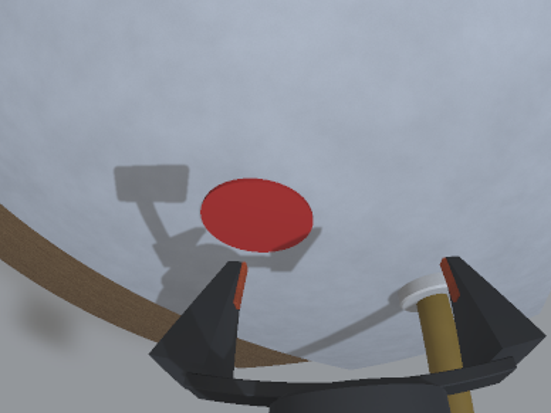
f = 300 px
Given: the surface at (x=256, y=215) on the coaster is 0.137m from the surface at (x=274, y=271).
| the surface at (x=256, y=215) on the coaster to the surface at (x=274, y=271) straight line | 0.137m |
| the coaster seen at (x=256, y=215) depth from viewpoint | 0.322m |
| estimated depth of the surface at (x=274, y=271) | 0.429m |
